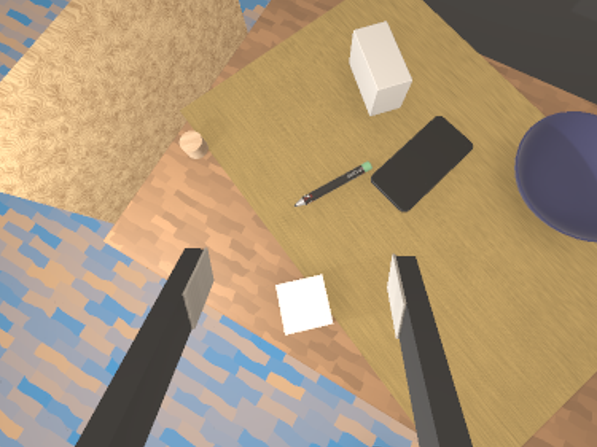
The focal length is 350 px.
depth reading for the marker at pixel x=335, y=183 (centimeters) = 49.2
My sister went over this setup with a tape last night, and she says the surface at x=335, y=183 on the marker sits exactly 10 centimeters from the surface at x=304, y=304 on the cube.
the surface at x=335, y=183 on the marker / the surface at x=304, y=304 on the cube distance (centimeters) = 10
